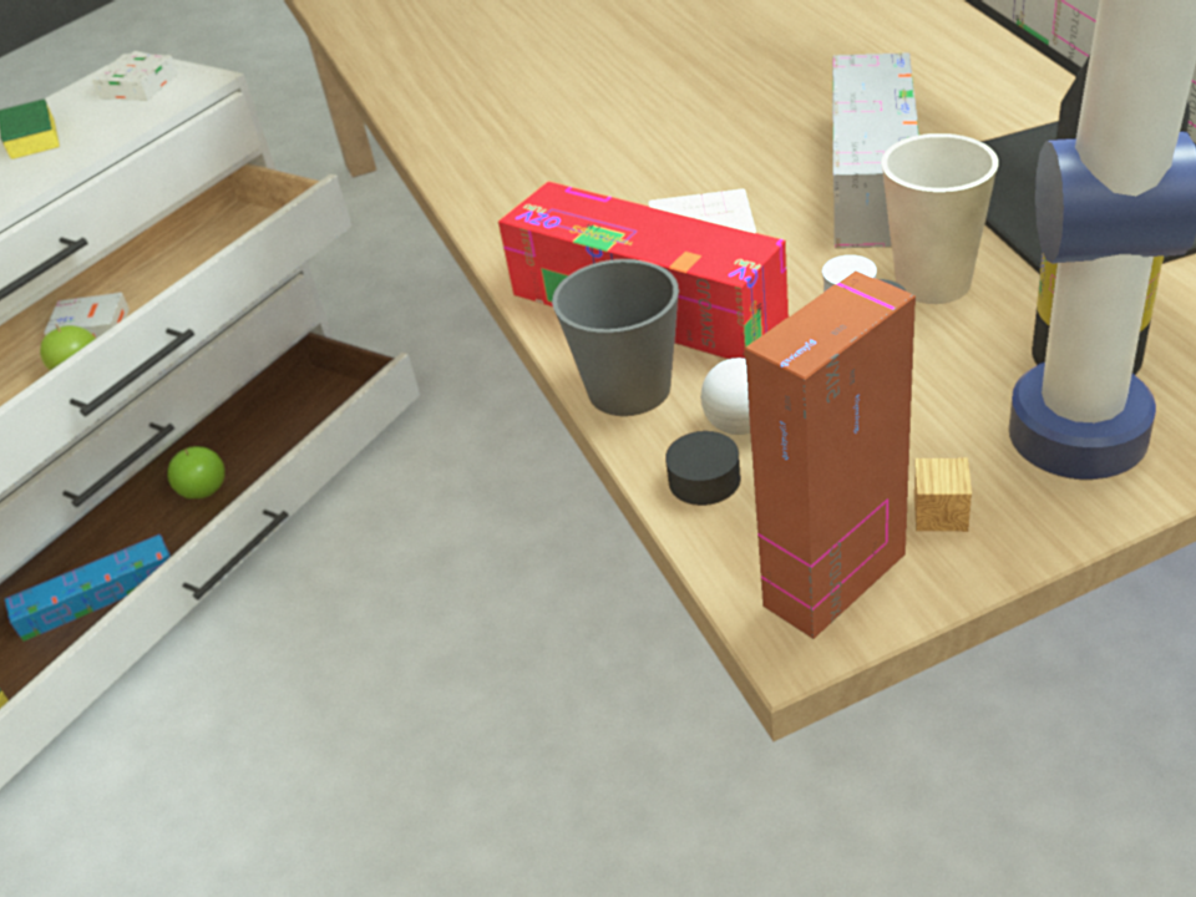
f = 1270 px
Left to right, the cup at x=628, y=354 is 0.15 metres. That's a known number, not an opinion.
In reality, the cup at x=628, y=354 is 0.15 metres wide.
